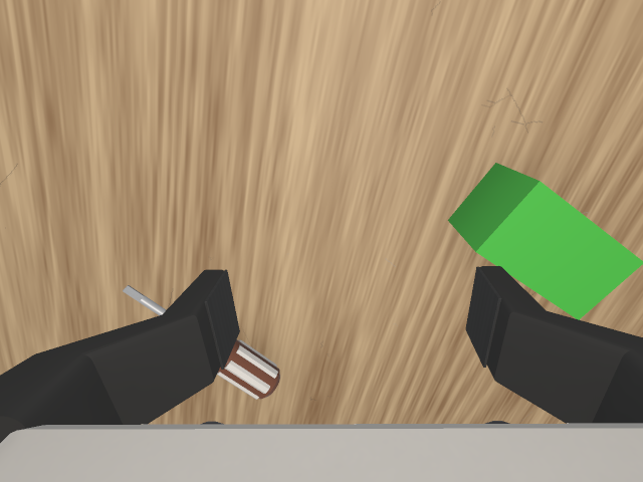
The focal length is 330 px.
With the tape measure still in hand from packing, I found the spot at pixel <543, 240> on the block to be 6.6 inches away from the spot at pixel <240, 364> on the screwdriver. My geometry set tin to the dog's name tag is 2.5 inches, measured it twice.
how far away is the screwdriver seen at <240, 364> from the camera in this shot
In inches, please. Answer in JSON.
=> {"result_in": 7.6}
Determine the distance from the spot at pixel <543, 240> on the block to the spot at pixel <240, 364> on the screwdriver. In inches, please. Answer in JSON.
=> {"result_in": 6.6}
